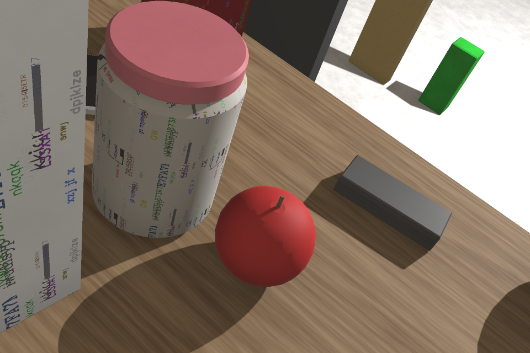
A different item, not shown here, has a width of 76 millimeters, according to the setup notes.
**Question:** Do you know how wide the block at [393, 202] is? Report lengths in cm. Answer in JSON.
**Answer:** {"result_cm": 3.6}

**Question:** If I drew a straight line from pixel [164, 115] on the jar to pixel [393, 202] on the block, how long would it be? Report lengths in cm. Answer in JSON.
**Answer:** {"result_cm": 21.1}

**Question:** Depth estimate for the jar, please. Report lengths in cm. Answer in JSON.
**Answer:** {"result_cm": 27.4}

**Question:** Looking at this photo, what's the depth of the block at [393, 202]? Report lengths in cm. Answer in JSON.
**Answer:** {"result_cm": 41.3}

